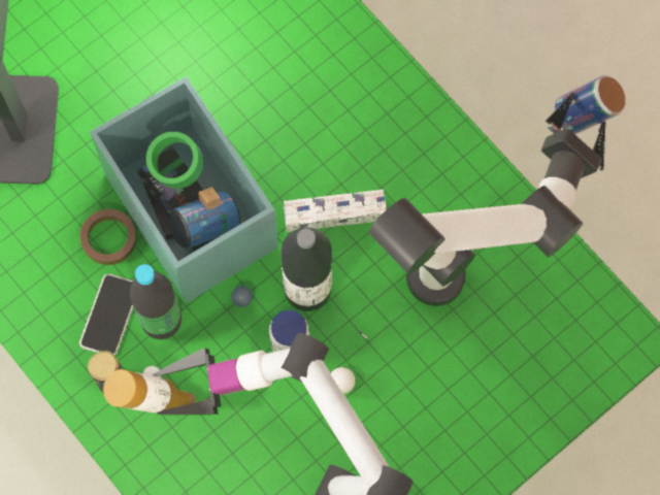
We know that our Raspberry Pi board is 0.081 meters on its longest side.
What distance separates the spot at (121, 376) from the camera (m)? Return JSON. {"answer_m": 2.7}
